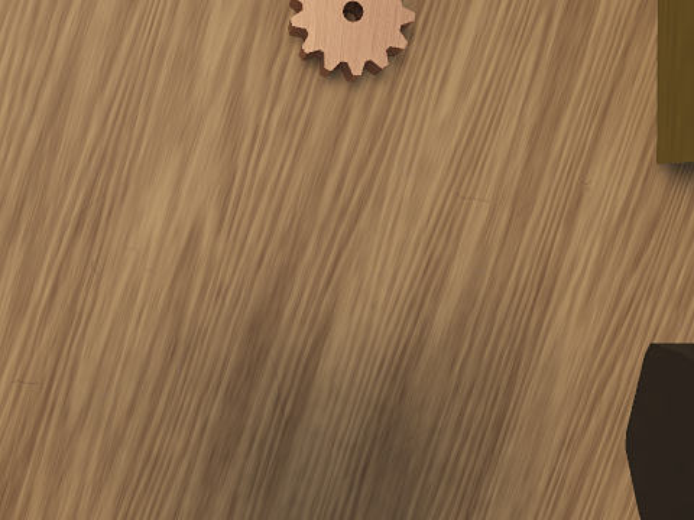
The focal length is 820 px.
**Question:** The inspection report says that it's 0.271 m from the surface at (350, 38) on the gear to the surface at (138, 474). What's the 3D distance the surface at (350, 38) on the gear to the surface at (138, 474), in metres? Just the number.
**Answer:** 0.271

